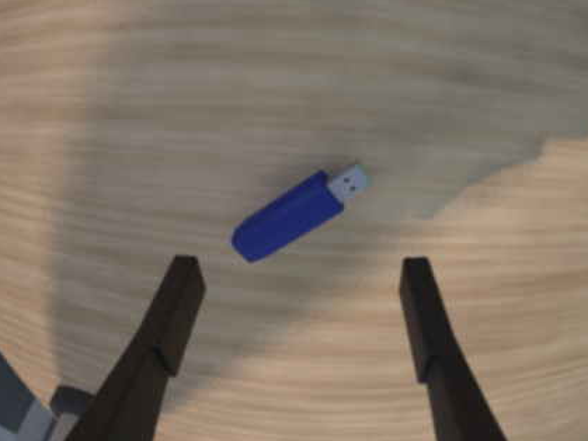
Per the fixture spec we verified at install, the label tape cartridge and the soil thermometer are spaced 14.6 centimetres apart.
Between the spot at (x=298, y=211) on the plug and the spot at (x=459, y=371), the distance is 6.7 centimetres.
